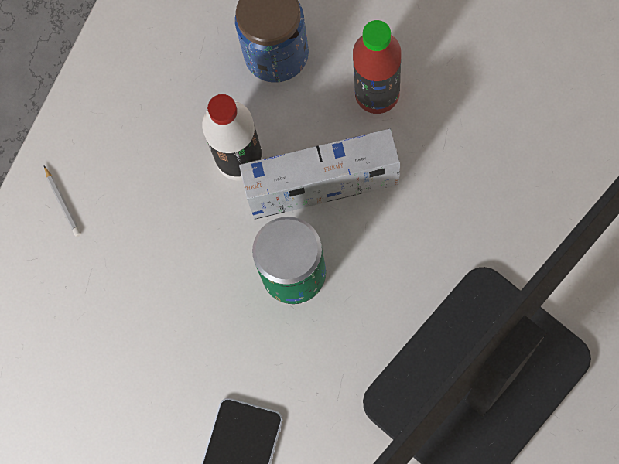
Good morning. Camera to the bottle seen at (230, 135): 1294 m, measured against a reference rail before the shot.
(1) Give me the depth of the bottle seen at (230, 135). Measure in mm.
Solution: It looks closer to 1294 millimetres, so I'd double-check that 1294 m.
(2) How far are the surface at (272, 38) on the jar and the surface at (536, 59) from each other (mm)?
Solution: about 327 millimetres
